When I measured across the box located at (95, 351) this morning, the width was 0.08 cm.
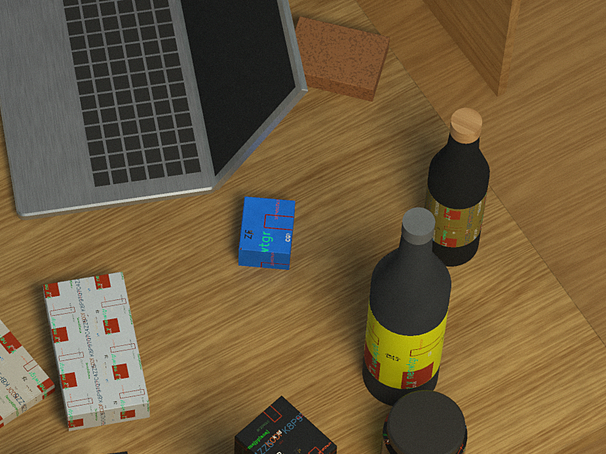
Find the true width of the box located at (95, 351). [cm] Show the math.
0.08 cm can't be right, so I'll go by the picture.
Depth ~ 296.6 cm
Edges: (55, 358), (136, 343)
Span in pixels = sqrt((136 - 55)**2 + (358 - 343)**2) = 82 px
Focal length ~ 2990 px
Real span = depth * span in pixels / focal length = 296.6 * 82 / 2990 = 8.1 cm
